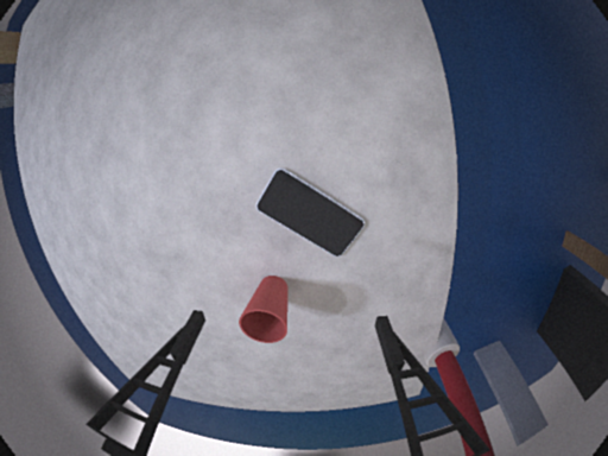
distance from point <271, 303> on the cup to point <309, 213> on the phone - 133 mm
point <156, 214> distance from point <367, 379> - 597 mm
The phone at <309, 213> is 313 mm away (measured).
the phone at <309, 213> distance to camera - 313 mm
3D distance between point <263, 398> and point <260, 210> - 580 mm
